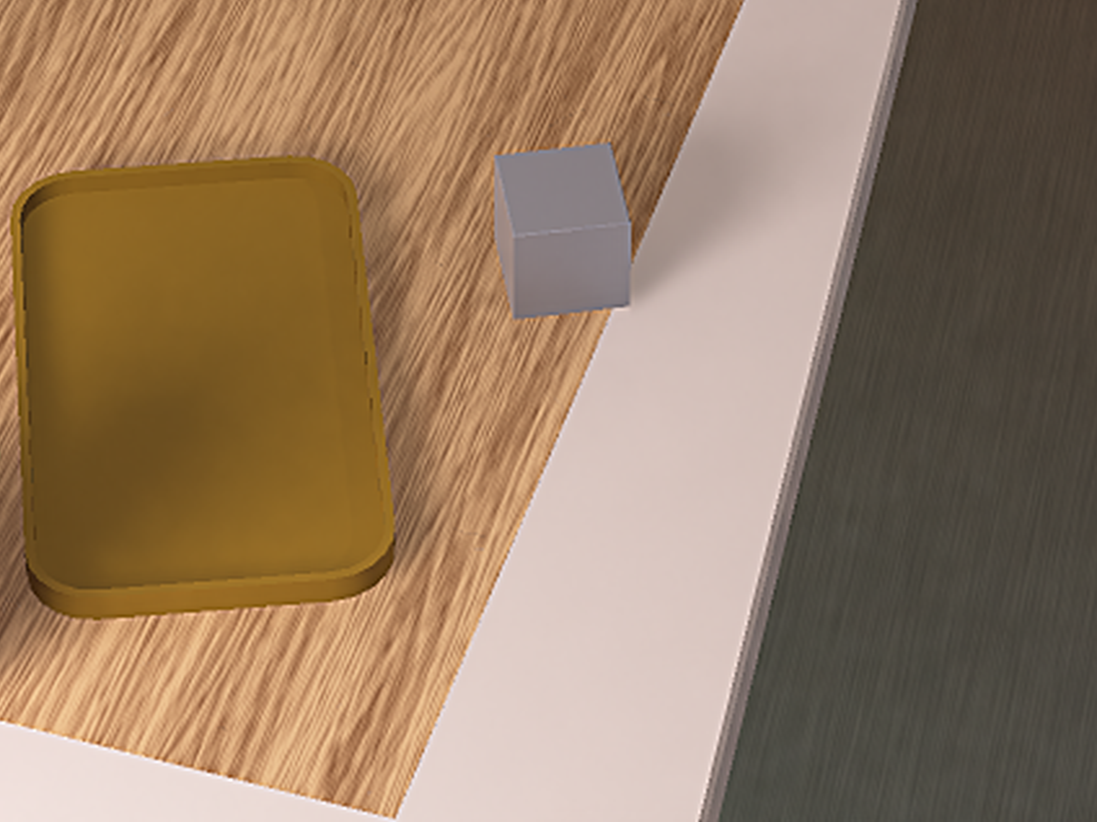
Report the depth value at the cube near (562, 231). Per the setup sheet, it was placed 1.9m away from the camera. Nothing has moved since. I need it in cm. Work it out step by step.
Depth = 190.0 cm (your figure)
So the depth is 190.0 cm.
